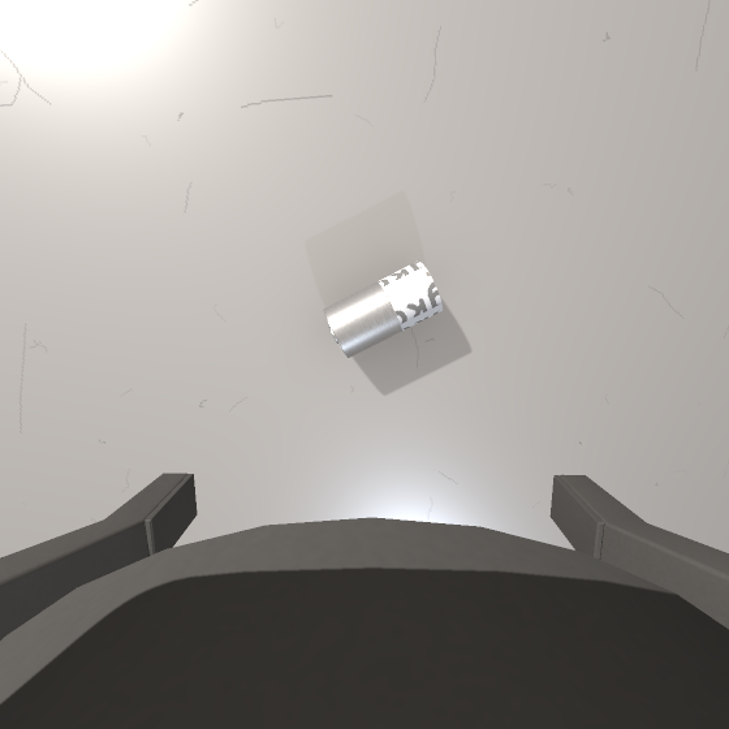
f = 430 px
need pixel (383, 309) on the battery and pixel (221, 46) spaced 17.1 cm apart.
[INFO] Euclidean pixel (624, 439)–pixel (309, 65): 25.6 cm
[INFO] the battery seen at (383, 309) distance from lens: 18.8 cm
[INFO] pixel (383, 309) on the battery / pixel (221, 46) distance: 12.7 cm
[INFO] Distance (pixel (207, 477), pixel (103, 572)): 14.9 cm
